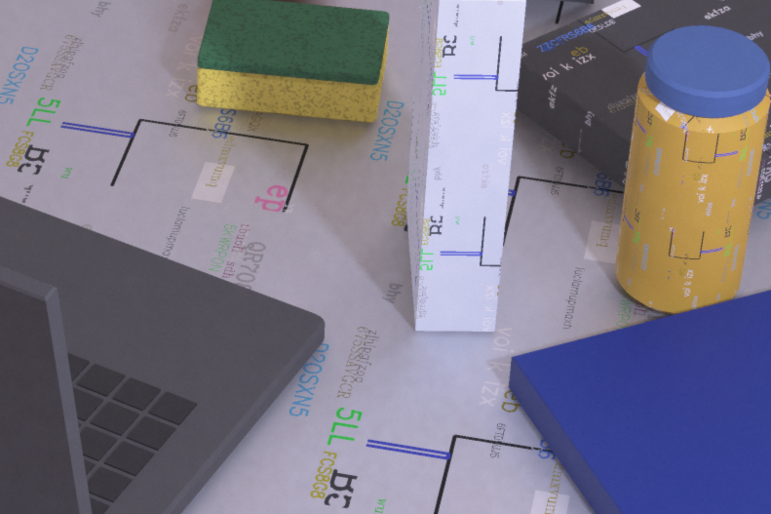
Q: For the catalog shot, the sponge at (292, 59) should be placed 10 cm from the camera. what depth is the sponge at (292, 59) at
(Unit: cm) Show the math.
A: Real size ≈ 9.6 cm
Endpoints: (200, 49), (384, 67)
Size in pixels = √((384 - 200)² + (67 - 49)²) = 185 px
Focal length ≈ 2830 px
Distance from the camera = focal length × real size / size in pixels = 2830 × 9.6 / 185 = 146.9 cm
